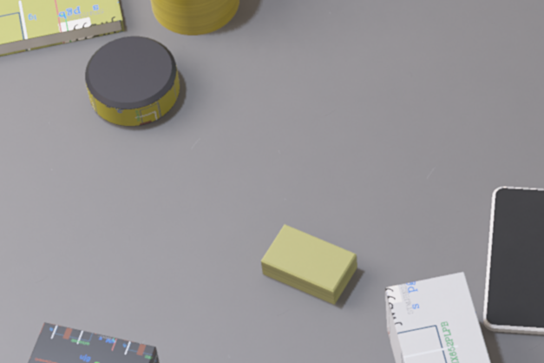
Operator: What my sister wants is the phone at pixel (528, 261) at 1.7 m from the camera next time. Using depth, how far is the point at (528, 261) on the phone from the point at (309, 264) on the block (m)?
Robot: 0.2 m
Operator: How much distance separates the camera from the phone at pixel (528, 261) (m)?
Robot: 1.8 m
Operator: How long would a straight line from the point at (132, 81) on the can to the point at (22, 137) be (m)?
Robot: 0.1 m
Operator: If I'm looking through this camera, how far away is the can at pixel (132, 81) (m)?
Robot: 1.9 m
